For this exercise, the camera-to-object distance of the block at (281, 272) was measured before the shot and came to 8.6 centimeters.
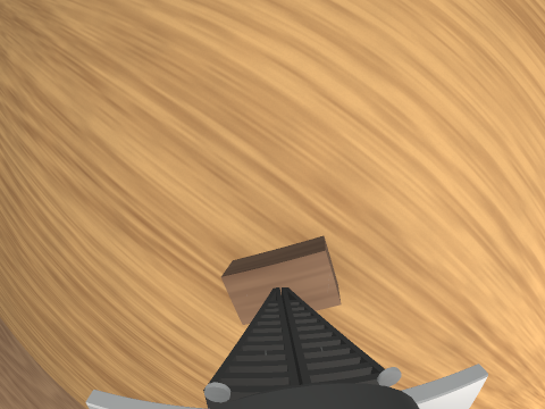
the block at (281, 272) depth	8.6 centimeters
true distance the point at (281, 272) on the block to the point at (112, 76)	10.7 centimeters
